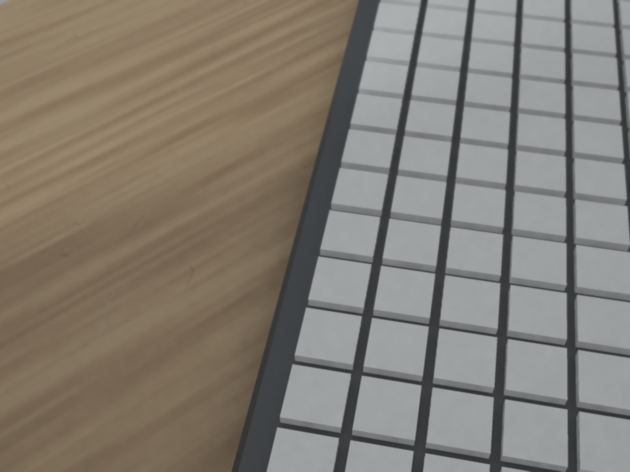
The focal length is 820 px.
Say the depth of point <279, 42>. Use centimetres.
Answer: ~34.1 cm.
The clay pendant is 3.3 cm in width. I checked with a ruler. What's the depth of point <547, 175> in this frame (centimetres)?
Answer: ~26.7 cm.
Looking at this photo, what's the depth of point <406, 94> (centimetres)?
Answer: ~29.8 cm.
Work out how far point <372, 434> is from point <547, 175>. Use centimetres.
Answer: ~11 cm.
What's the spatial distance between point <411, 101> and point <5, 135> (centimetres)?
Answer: ~15 cm.
